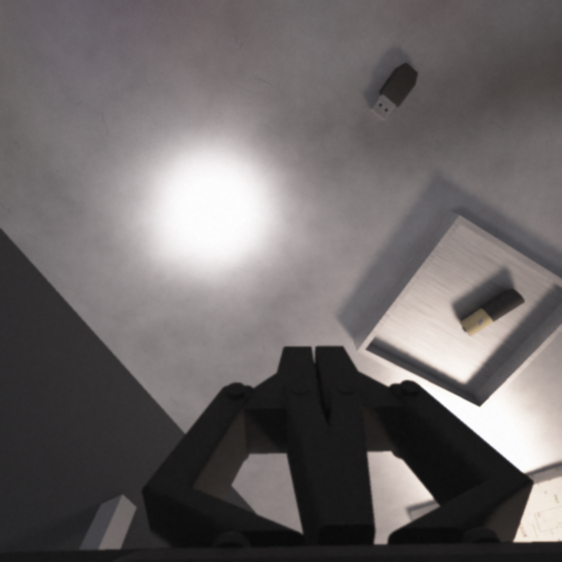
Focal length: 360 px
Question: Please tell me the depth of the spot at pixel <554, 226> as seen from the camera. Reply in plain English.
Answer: 28.6 centimeters, roughly.

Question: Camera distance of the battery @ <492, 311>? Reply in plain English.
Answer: It's roughly 29.7 centimeters from the lens.

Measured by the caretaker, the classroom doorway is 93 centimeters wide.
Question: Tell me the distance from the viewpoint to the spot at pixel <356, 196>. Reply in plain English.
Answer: I'd say 27.8 centimeters.

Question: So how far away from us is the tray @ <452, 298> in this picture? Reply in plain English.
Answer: 30.7 centimeters, roughly.

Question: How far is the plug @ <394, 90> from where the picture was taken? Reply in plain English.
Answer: Around 24.4 centimeters.

